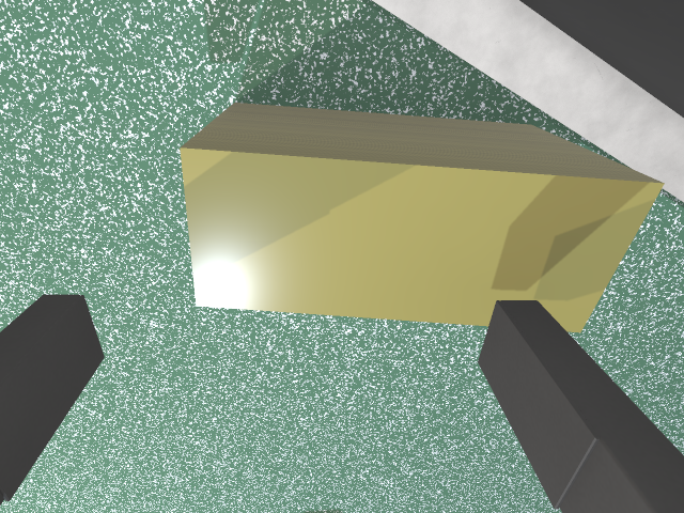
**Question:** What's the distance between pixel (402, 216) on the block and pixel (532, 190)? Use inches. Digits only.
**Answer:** 1.3

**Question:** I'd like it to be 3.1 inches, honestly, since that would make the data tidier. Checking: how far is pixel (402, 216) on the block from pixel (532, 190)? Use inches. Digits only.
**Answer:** 1.3

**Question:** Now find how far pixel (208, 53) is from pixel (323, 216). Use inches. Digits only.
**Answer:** 3.5

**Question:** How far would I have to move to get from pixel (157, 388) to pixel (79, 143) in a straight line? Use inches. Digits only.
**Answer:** 5.9

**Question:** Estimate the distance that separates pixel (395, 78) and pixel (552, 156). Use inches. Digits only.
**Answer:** 2.5

